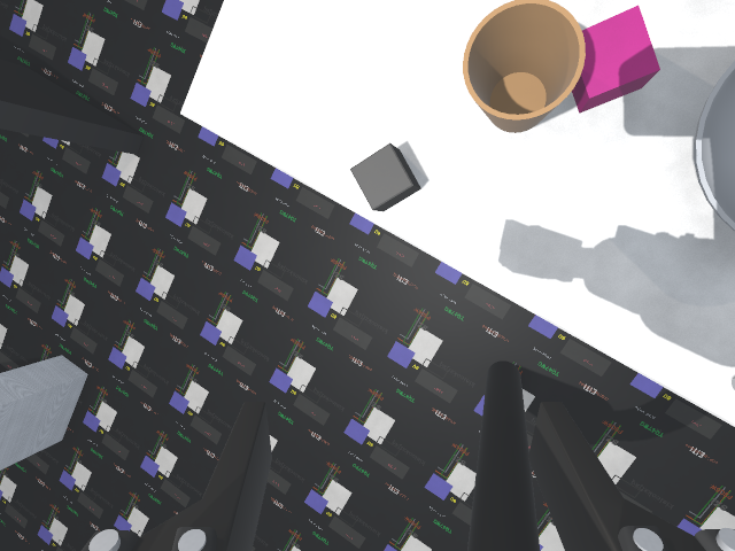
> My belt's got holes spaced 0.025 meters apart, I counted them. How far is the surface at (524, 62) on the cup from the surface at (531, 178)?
0.082 meters
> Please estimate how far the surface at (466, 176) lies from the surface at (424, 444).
1.168 meters
